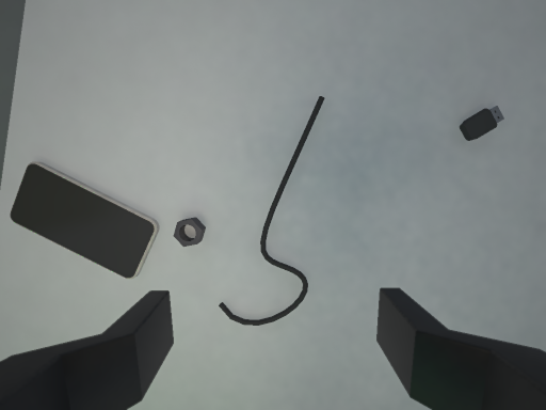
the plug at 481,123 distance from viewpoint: 22 cm
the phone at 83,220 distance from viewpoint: 25 cm
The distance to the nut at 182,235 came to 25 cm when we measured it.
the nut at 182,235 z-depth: 25 cm
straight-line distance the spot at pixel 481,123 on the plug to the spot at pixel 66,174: 41 cm
